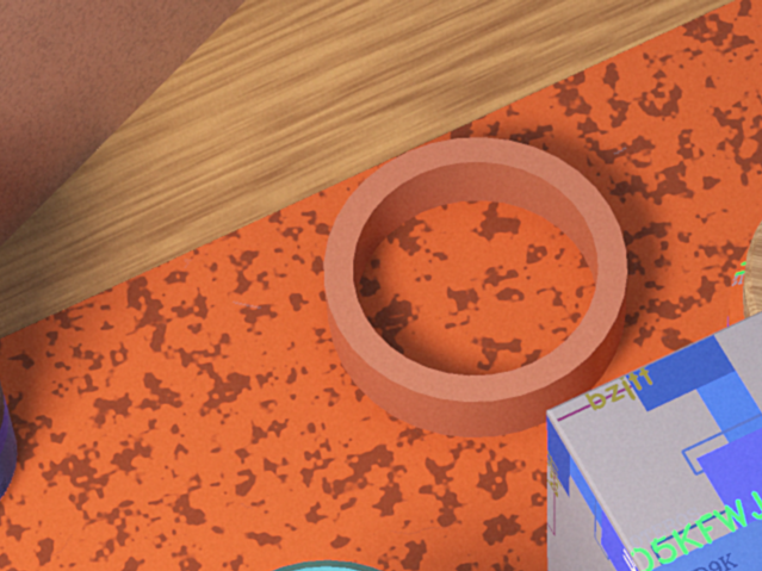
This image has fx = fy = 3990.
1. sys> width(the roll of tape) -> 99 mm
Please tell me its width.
No need to estimate: it's 99 mm.
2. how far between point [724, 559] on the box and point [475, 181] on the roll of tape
I get 318 mm.
